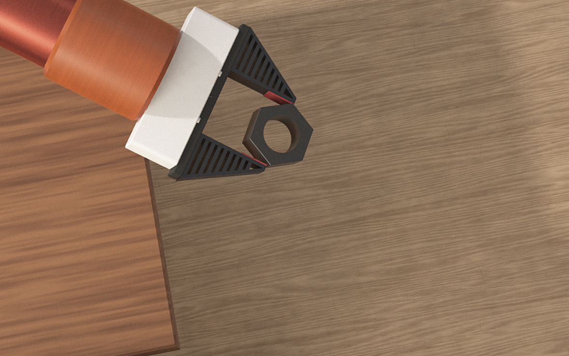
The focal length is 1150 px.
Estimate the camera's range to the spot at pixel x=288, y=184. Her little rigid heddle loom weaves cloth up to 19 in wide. roughly 67.9 in
